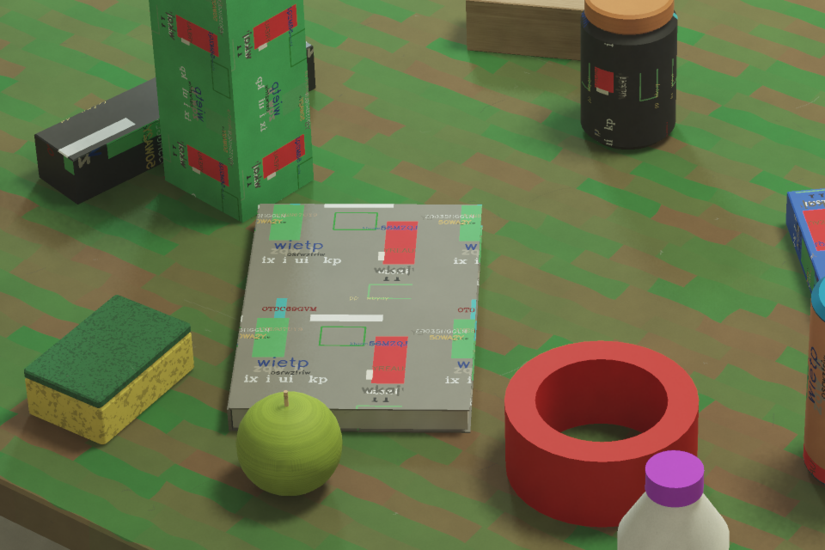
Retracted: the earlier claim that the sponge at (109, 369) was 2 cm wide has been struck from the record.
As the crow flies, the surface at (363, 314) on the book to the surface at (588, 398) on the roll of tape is 16 cm.
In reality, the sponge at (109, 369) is 7 cm wide.
